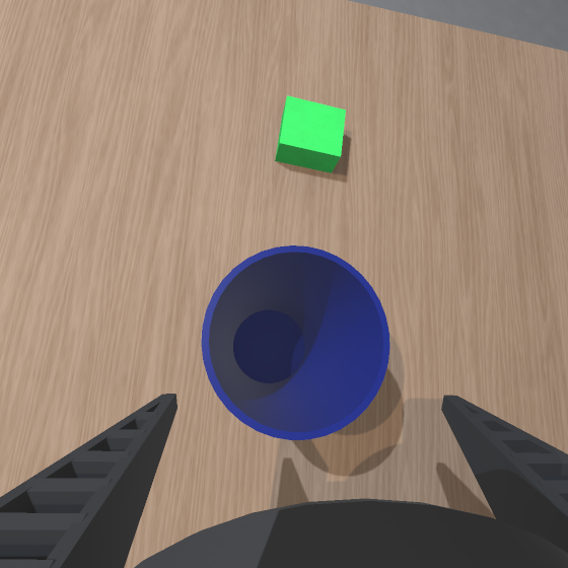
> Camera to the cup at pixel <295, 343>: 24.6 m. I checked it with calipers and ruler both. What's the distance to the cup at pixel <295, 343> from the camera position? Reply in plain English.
Roughly 24.6 centimetres. The 24.6 m figure must have the wrong number or unit.
